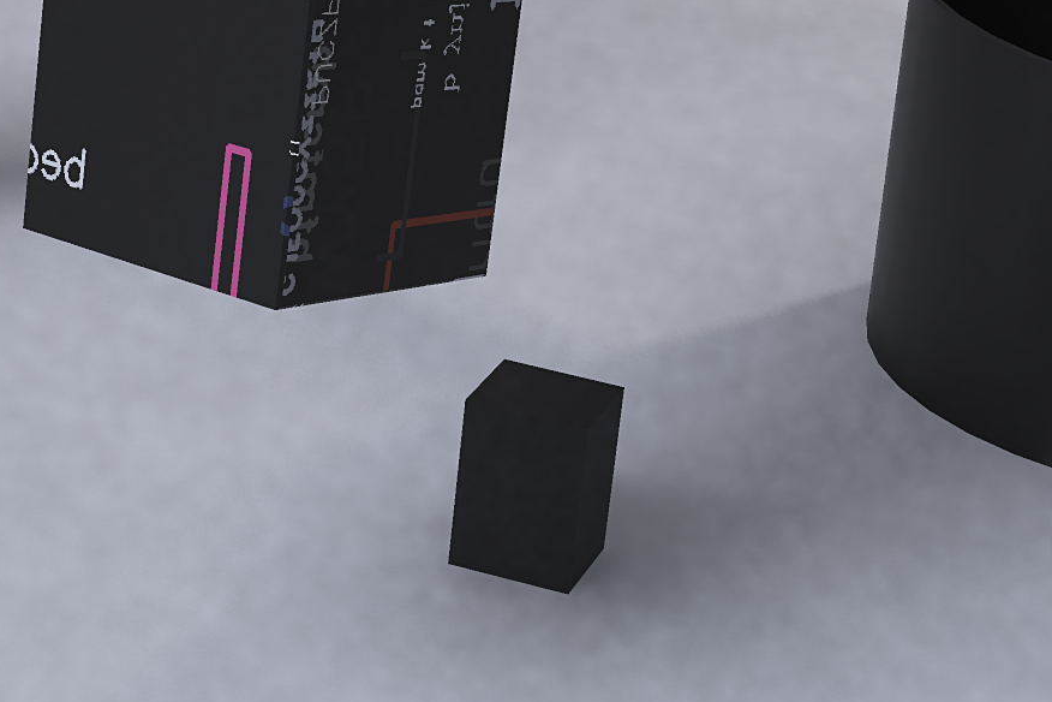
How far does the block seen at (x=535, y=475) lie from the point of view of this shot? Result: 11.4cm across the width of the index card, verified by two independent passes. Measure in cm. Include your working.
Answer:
True size ≈ 4.1 cm
Endpoints: (459, 466), (610, 486)
Size in the image = √((610 - 459)² + (486 - 466)²) = 152 px
Focal length ≈ 3380 px
Distance = focal length × true size / size in the image = 3380 × 4.1 / 152 = 91.2 cm
